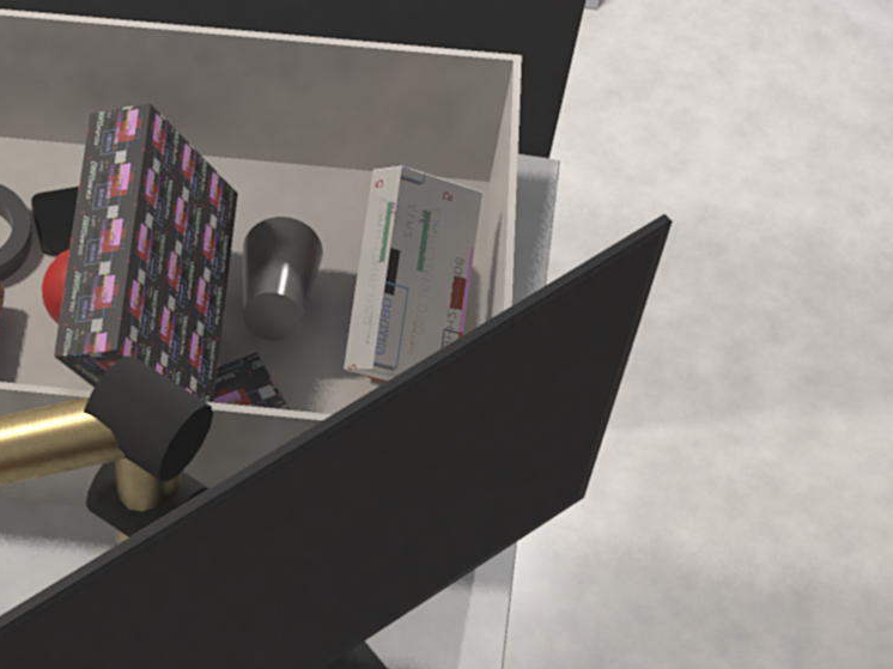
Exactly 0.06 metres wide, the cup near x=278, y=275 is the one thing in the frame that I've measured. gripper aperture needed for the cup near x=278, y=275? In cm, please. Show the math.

Physical span = 6.0 cm (given)
So the width is 6.0 cm.
